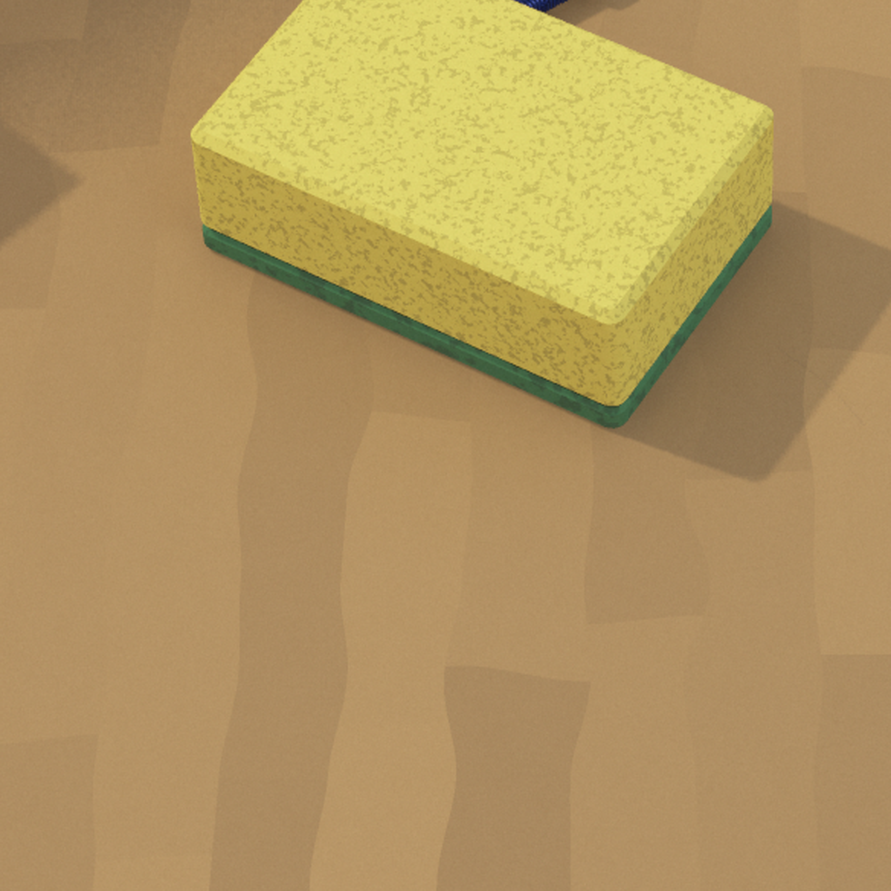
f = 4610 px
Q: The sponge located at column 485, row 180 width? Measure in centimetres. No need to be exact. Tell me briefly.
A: Probably around 7 centimetres.
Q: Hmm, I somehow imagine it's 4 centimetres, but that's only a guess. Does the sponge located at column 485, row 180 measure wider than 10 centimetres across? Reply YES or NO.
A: NO
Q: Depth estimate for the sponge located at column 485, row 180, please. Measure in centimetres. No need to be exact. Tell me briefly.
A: Close to 90 centimetres.
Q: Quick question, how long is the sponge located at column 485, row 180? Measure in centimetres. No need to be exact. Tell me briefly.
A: It's about 11 centimetres long.
